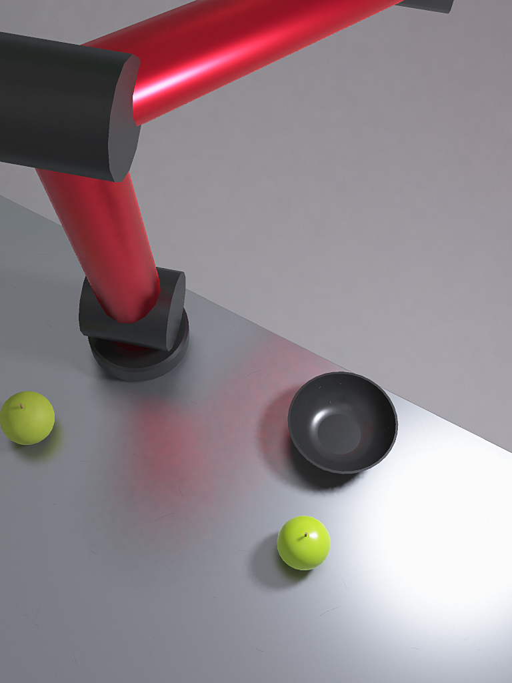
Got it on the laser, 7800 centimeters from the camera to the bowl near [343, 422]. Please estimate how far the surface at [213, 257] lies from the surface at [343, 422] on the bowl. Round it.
106 centimeters
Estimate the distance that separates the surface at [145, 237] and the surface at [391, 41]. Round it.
179 centimeters
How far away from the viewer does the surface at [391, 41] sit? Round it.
251 centimeters
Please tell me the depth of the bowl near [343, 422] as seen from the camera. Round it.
I think there's been a mix-up: it looks like 117 centimeters, not 7800 centimeters.
